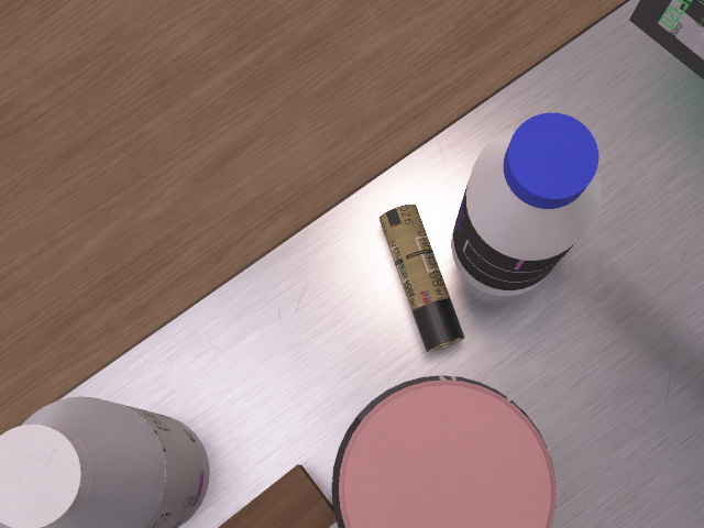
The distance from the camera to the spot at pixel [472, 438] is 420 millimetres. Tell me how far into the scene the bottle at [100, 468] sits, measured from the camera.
377 millimetres.
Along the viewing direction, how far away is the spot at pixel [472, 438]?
420 millimetres.
